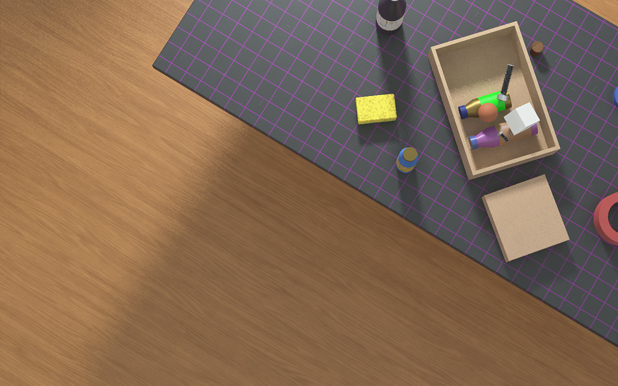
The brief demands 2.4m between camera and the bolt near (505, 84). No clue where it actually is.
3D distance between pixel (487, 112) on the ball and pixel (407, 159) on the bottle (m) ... 0.22
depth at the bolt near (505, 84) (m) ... 2.48
